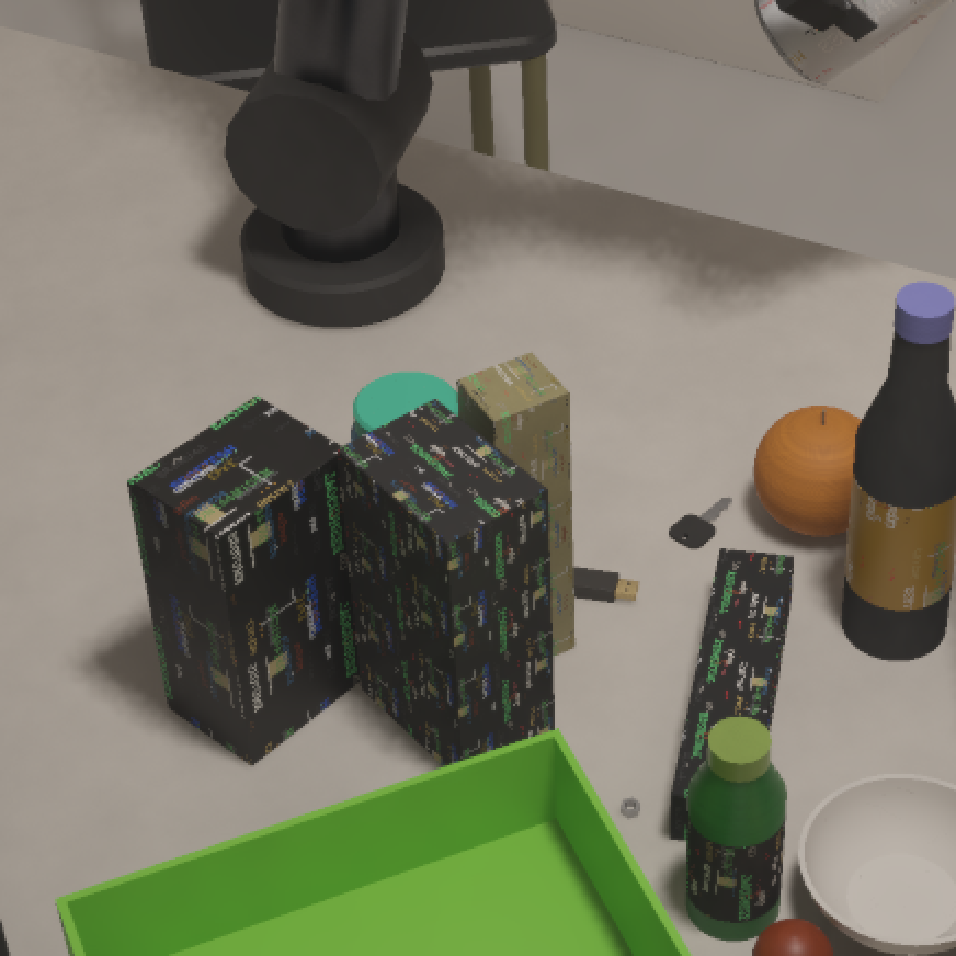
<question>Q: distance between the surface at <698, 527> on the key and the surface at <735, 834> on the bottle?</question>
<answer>311 mm.</answer>
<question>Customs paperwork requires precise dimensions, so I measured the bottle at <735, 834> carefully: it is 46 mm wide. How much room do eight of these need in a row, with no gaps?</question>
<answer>368 mm.</answer>
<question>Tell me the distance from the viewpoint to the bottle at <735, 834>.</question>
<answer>1128 mm.</answer>
